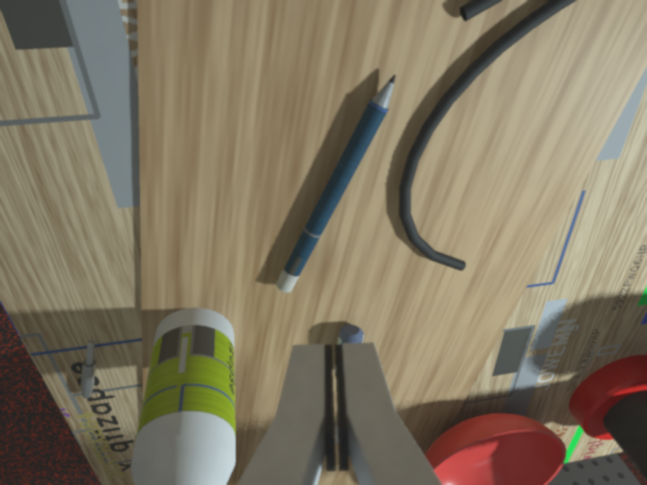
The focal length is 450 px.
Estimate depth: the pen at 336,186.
The pen at 336,186 is at a depth of 23 cm.

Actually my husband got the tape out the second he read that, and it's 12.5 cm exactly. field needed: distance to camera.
The z-distance from the camera to the pen at 336,186 is 12.5 cm.

